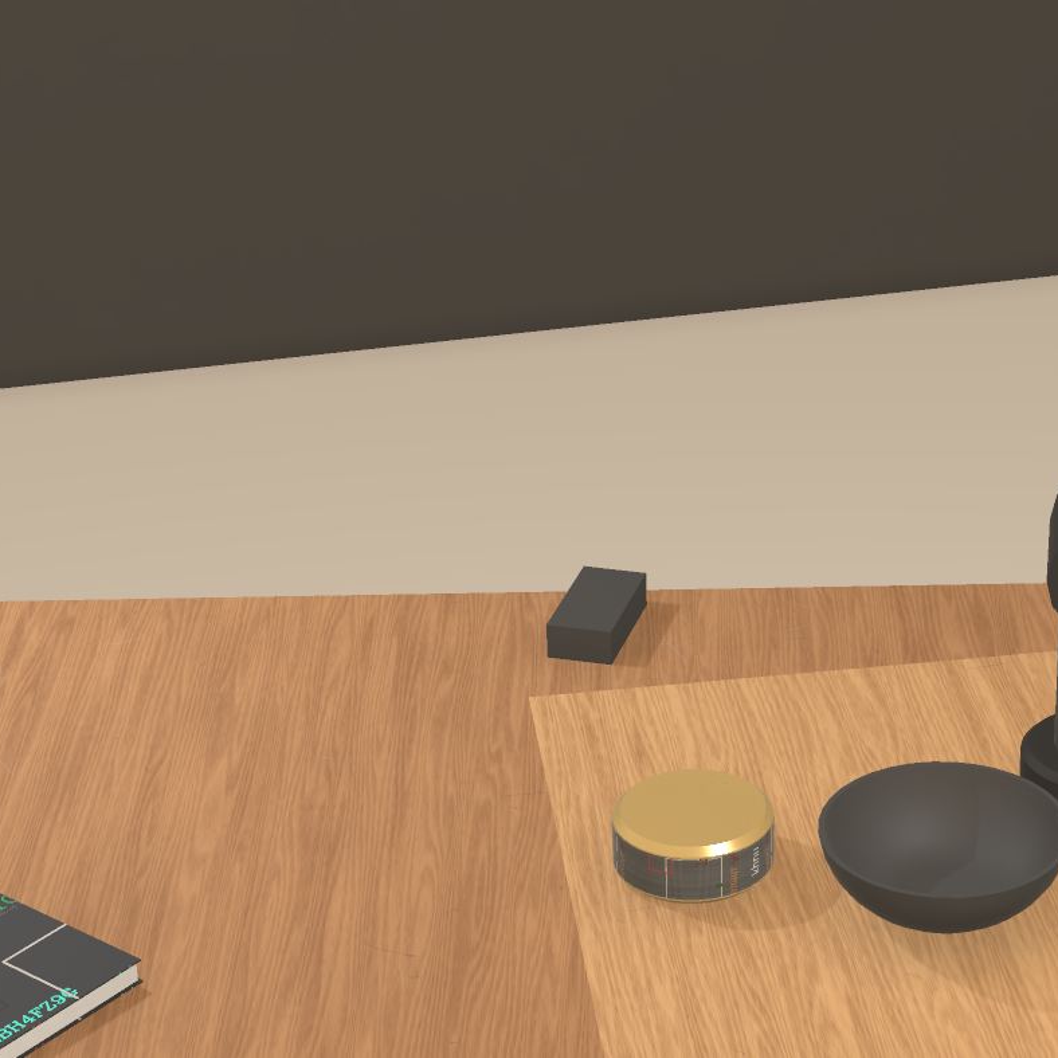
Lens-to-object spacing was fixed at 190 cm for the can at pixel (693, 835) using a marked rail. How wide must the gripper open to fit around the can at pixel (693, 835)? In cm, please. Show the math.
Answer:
Depth ≈ 190.0 cm (from the question)
Opposite edges: (612, 836), (774, 836)
Apparent span = 774 - 612 = 162 px
Focal length ≈ 3170 px
Real span = depth × apparent span / focal length = 190.0 × 162 / 3170 = 9.7 cm
